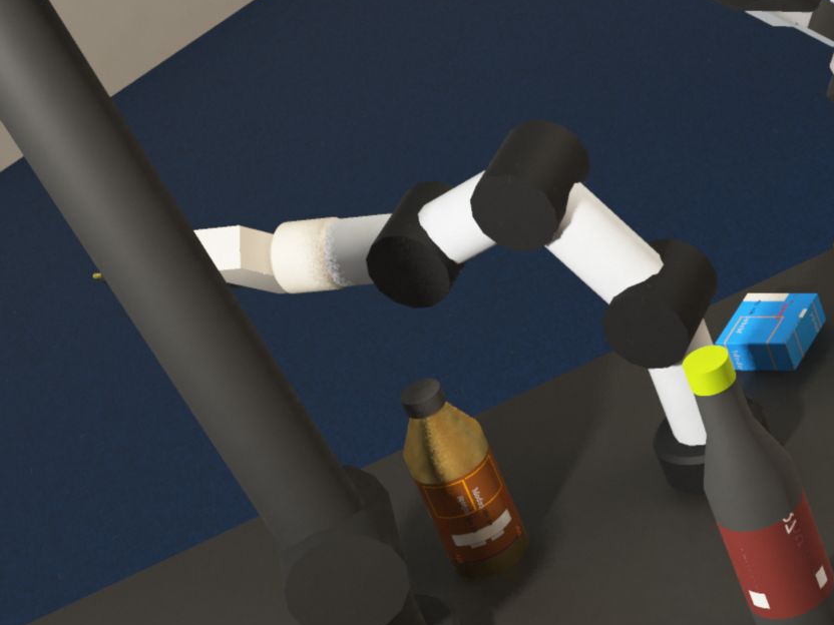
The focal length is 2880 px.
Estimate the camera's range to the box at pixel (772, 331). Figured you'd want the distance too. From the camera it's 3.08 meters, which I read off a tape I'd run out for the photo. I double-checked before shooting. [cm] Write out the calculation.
Distance: about 308.0 cm, as given
There's nothing to calculate: the depth is 308.0 cm.
